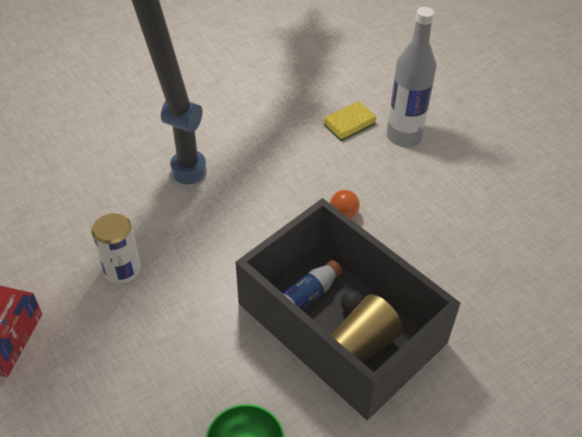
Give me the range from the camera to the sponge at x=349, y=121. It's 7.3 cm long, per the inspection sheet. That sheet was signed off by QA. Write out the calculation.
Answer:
True size = 7.3 cm (as stated)
Endpoints: (329, 130), (370, 110)
Apparent size = √((370 - 329)² + (130 - 110)²) = 46 px
Focal length ≈ 760 px
Distance from the camera = focal length × true size / apparent size = 760 × 7.3 / 46 = 120.6 cm
